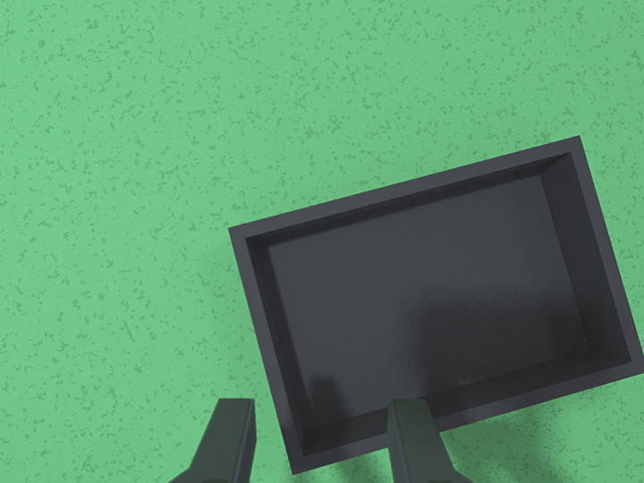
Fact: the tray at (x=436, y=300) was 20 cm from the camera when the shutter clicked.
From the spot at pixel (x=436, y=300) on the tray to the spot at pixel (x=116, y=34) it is 18 cm.
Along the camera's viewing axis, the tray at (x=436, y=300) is 20 cm out.
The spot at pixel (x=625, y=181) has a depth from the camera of 21 cm.
